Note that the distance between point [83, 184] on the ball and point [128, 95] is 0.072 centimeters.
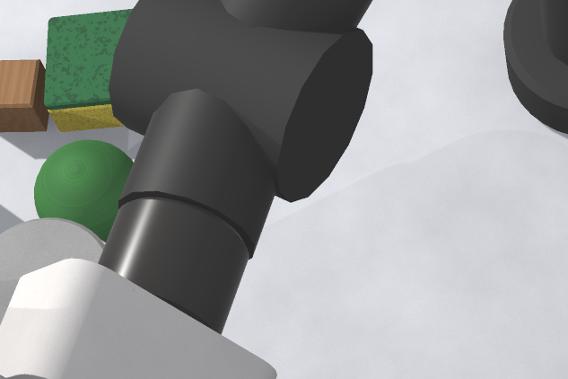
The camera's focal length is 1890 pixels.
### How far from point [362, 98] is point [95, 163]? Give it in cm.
About 22 centimeters

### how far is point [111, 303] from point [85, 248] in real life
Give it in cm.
About 19 centimeters

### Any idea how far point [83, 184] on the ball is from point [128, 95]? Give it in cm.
It looks closer to 21 centimeters, so I'd double-check that 0.072 centimeters.

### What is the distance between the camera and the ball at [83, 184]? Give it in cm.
About 95 centimeters

